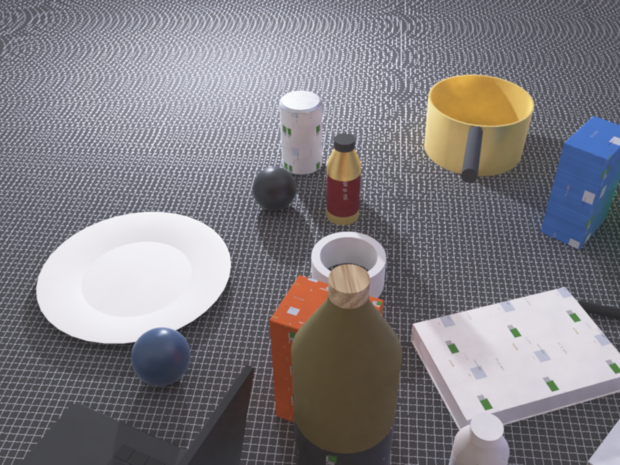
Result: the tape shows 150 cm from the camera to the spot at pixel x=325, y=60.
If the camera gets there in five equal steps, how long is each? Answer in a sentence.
That comes to 30 cm.
